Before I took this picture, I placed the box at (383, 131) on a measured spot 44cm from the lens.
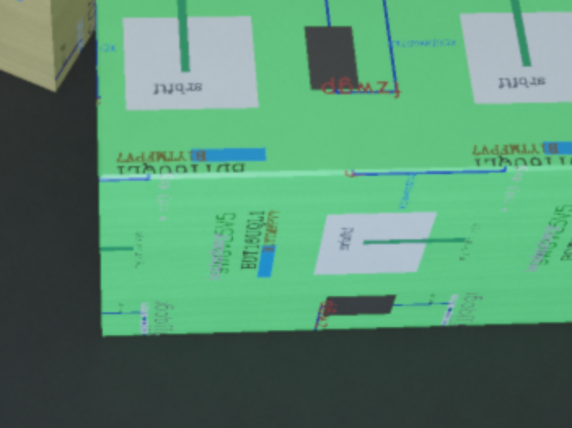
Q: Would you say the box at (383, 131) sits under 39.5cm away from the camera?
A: No.
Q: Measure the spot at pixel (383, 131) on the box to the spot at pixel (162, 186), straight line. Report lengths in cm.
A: 6.3cm.
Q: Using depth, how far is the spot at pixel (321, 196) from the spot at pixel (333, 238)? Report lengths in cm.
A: 2.5cm.
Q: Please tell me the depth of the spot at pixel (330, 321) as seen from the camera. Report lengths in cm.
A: 51.2cm.
